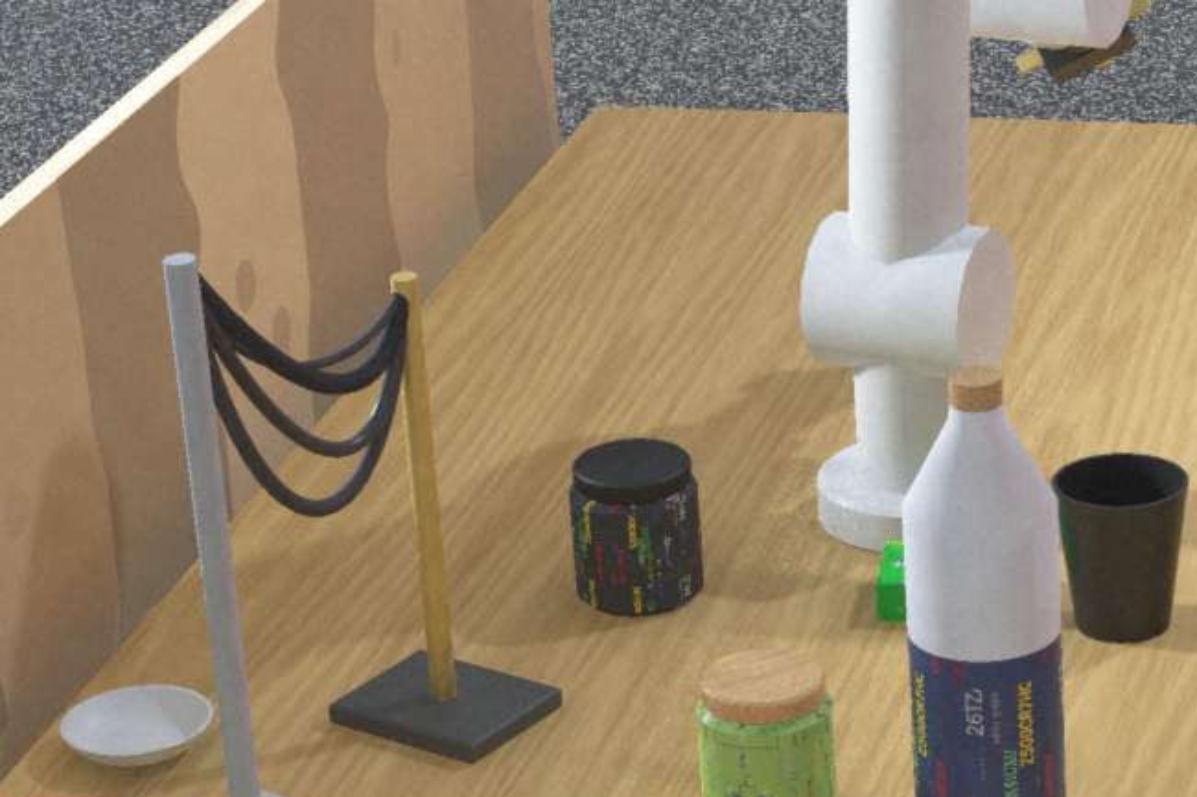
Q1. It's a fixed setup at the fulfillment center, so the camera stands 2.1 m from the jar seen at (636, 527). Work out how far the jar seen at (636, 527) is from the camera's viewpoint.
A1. 2.1 m

